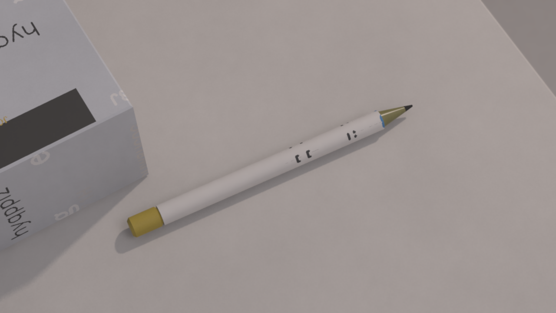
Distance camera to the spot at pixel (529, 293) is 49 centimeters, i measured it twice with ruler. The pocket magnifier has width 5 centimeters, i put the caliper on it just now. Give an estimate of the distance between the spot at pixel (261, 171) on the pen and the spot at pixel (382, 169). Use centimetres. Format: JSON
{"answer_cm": 6.2}
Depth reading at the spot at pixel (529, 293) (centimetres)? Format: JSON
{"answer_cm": 49}
